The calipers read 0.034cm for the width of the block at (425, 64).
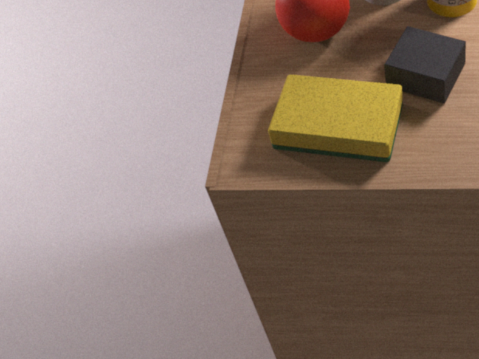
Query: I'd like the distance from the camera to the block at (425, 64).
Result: 68.6cm.
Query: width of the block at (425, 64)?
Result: About 6.3cm, going by the photo. Is 0.034cm a typo?
